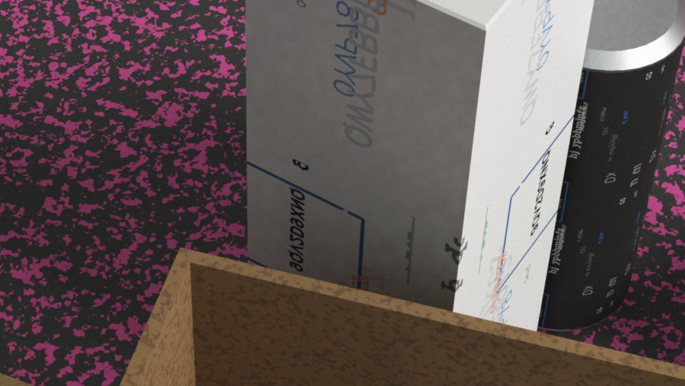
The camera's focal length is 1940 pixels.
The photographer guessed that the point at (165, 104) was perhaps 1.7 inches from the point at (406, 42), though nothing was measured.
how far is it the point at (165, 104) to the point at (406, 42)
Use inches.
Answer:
10.2 inches
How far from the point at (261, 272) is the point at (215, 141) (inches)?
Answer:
7.9 inches
